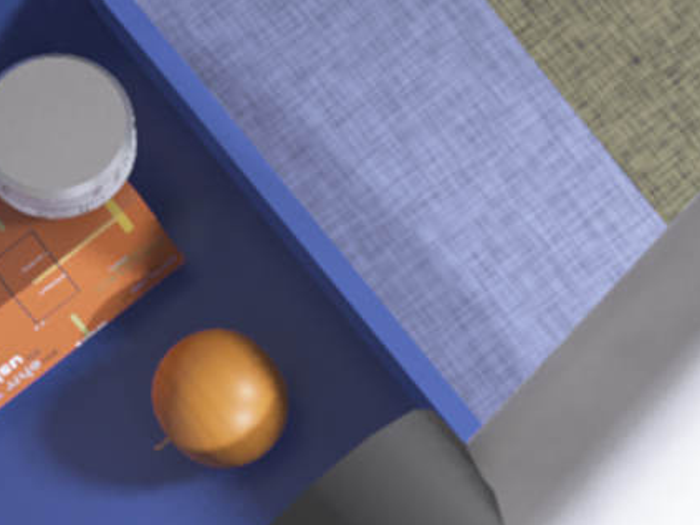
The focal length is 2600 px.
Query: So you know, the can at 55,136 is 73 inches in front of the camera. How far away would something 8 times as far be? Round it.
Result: 584 inches
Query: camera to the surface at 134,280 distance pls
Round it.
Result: 76 inches
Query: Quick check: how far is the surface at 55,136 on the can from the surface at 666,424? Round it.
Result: 37 inches
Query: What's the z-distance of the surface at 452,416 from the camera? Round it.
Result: 70 inches
